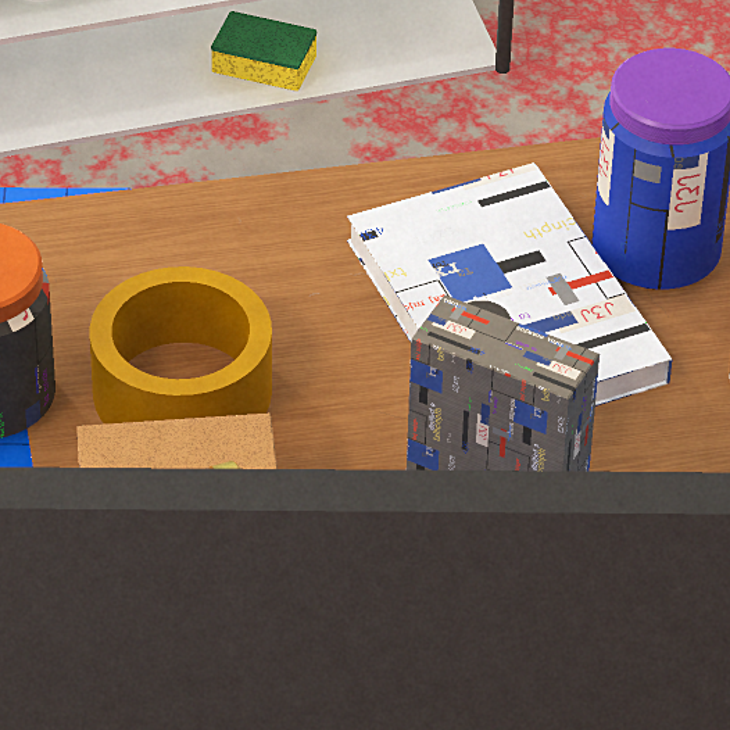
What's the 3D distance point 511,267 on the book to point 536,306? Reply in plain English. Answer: Going straight from point 511,267 on the book to point 536,306 covers 0.03 m.
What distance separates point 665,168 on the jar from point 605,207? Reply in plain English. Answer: The straight-line distance between point 665,168 on the jar and point 605,207 is 0.06 m.
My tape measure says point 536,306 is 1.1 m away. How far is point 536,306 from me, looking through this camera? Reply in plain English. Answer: The depth of point 536,306 is 1.1 m.
